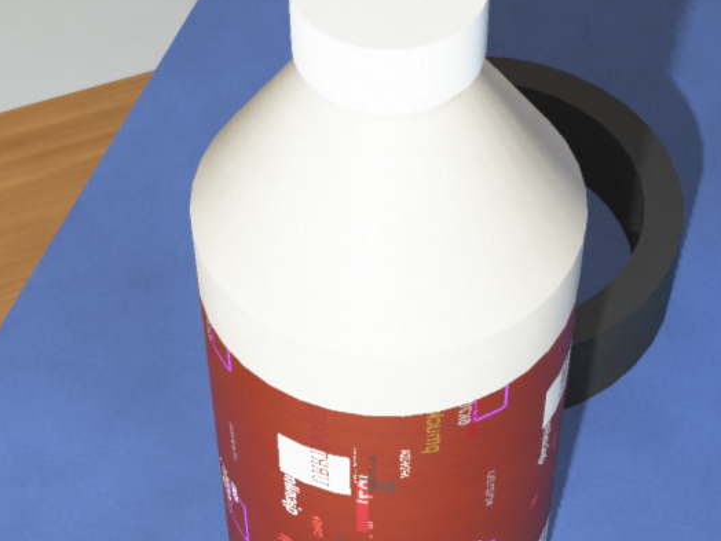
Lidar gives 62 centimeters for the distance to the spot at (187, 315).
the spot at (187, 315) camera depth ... 62 centimeters
